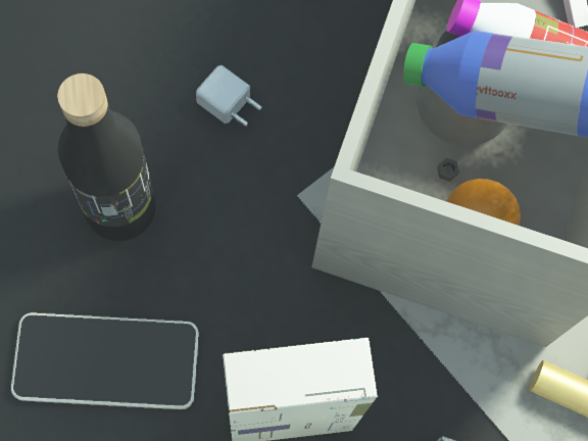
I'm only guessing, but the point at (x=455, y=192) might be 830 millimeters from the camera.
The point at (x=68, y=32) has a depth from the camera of 976 millimeters.
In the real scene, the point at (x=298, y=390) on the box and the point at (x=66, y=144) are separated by 236 millimeters, point to point.
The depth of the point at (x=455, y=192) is 887 millimeters.
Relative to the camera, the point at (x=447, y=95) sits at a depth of 784 millimeters.
